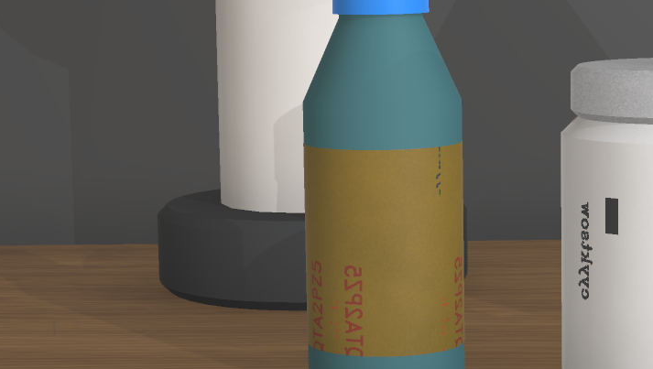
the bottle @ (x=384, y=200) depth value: 22.8 in.
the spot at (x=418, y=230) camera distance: 22.9 in.
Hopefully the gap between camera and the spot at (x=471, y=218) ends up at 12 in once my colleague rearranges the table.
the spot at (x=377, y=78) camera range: 22.8 in.
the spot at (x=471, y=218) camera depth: 35.7 in.
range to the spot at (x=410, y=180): 22.8 in.
